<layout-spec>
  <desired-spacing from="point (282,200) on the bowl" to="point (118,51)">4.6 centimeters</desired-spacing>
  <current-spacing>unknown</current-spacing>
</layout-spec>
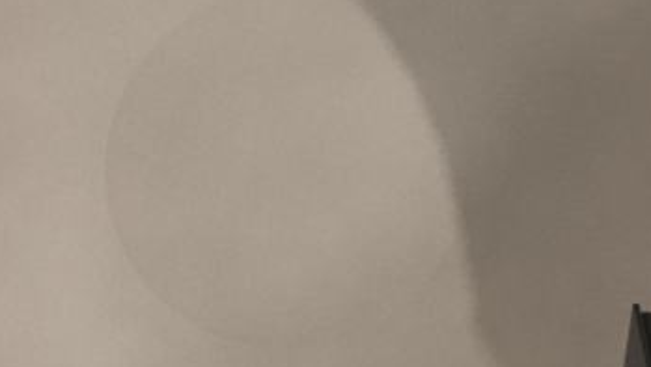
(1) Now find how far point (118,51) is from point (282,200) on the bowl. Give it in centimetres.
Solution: 4.1
